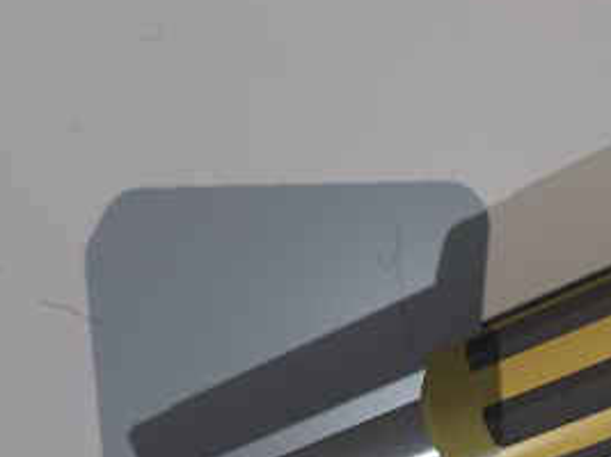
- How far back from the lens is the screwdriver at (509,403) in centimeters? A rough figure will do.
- 14 centimetres.
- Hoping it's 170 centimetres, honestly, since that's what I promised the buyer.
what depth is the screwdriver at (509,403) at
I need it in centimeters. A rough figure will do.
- 14 centimetres.
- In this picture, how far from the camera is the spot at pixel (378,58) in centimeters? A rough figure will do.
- 13 centimetres.
